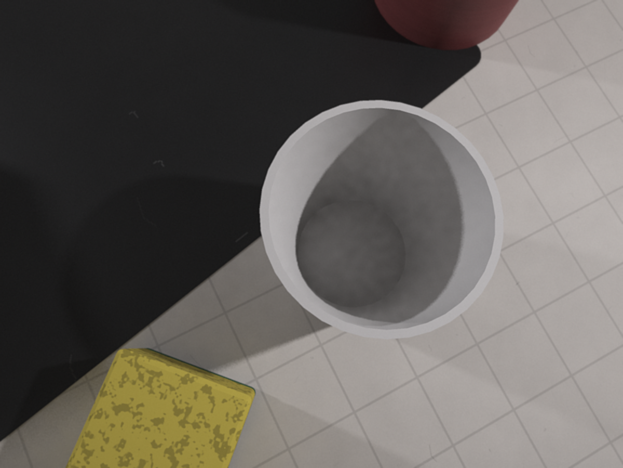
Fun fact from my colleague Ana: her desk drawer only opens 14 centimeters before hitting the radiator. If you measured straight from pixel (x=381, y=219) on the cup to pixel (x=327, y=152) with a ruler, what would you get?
6.2 centimeters

